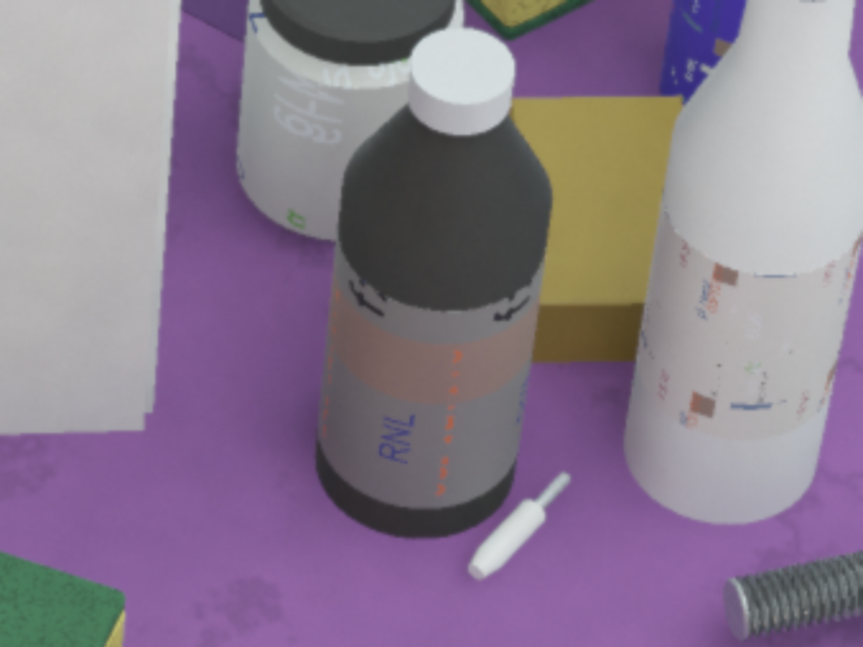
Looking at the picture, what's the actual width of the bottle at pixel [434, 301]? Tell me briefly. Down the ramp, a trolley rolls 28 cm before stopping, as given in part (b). roughly 6 cm
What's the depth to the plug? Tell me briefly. 187 cm from the camera.
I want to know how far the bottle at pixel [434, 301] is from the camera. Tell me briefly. 180 cm, roughly.
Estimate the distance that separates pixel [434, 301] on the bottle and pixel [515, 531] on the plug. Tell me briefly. Just about 11 cm.
